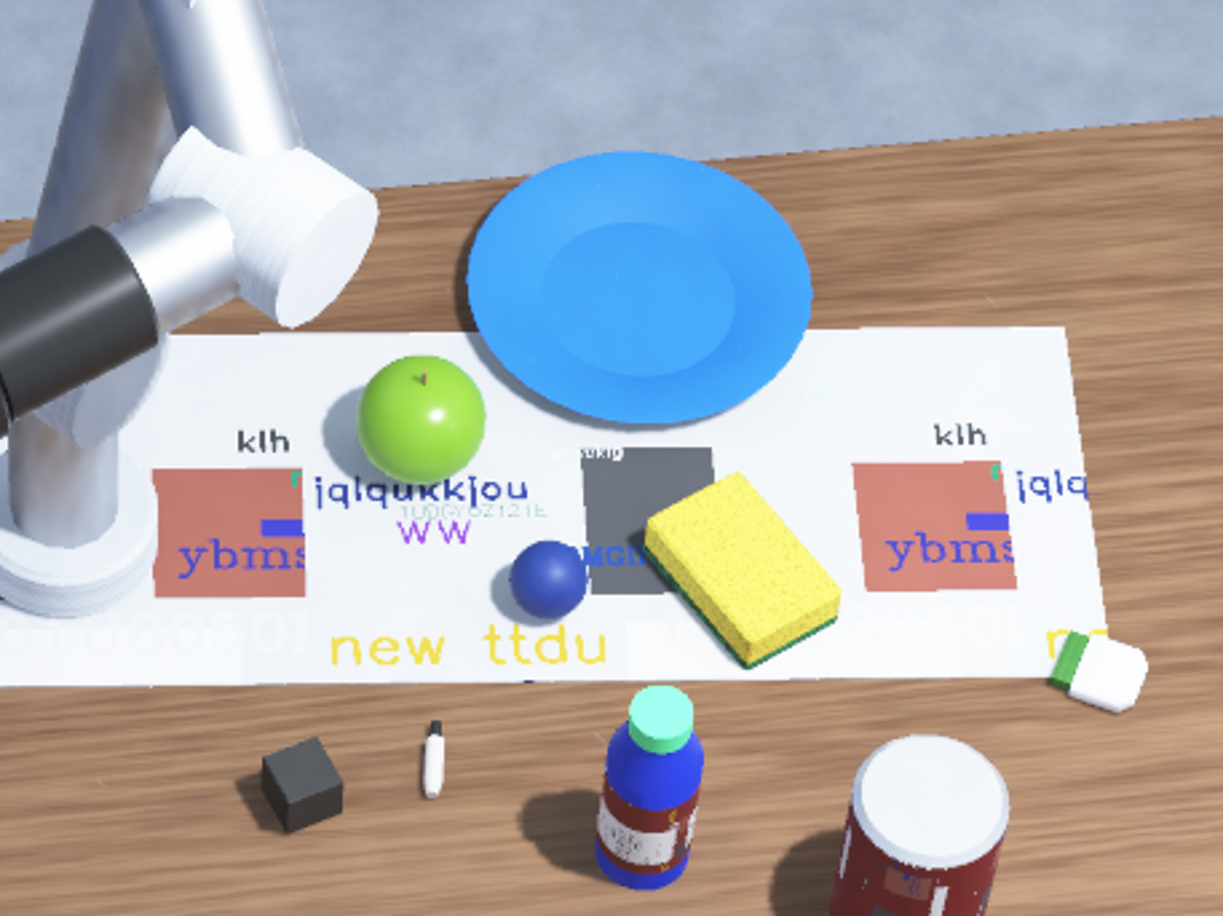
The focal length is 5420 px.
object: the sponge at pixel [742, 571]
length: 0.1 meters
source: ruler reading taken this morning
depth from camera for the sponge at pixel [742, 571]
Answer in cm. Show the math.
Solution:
Physical size = 10.0 cm (from the question)
Edges: (684, 500), (801, 639)
Size in pixels = √((801 − 684)² + (639 − 500)²) = 182 px
Depth = focal length × physical size ÷ size in pixels = 5420 × 10.0 ÷ 182 = 297.8 cm
